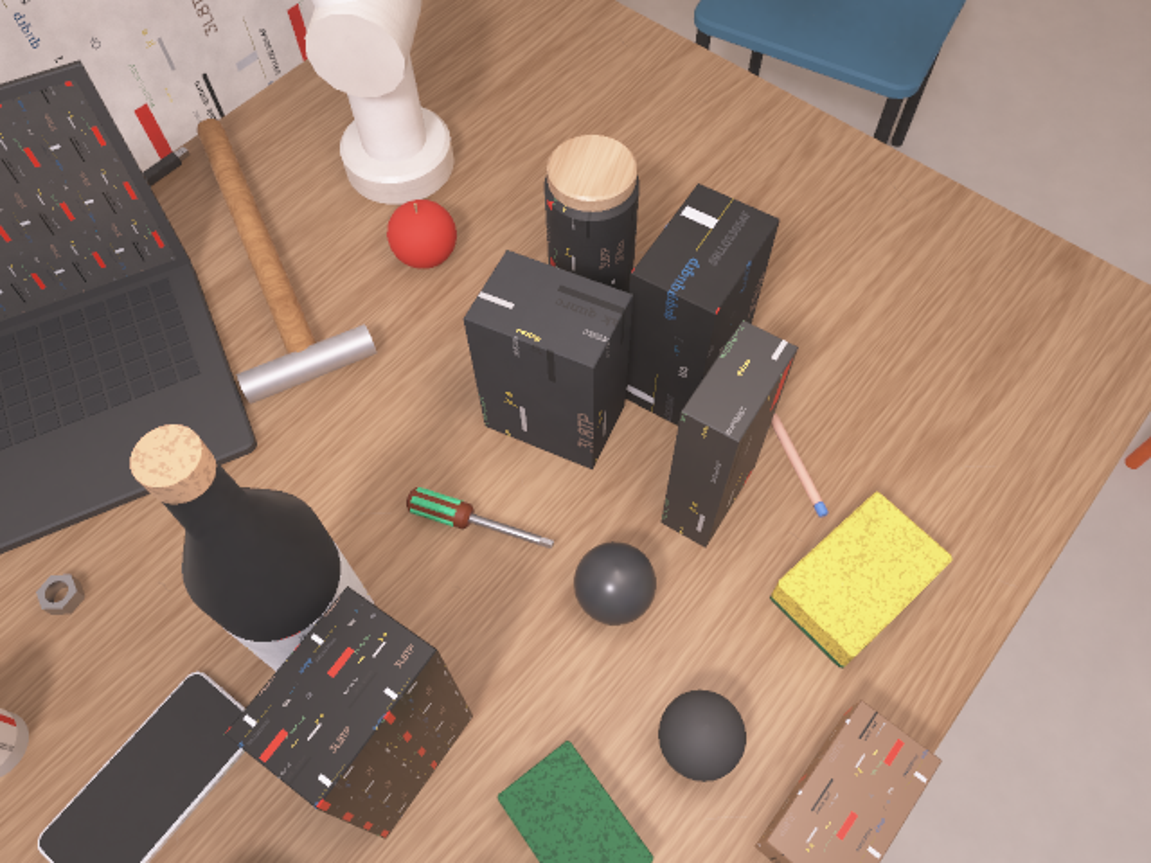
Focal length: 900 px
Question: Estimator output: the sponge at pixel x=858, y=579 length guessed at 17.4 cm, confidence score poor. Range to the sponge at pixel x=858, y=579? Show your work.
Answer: Actual span ≈ 11.3 cm
Edges: (803, 632), (912, 523)
Span in the image = √((912 - 803)² + (632 - 523)²) = 154 px
Depth = focal length · actual span / span in the image = 900 · 11.3 / 154 = 66.0 cm
